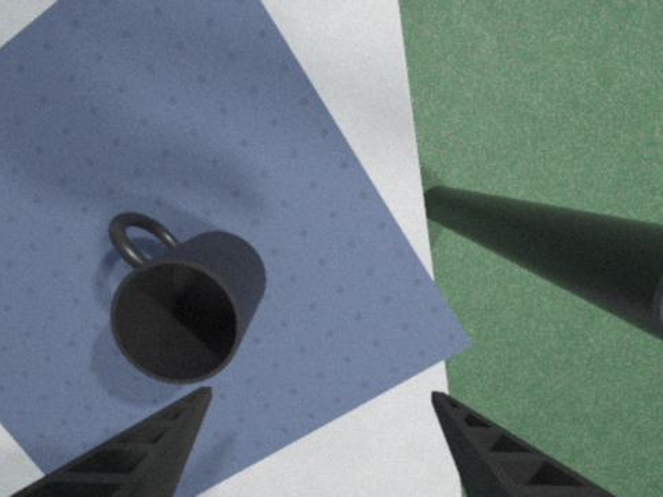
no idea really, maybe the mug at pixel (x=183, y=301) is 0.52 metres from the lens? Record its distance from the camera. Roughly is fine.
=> 0.32 metres
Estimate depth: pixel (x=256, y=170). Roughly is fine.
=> 0.3 metres
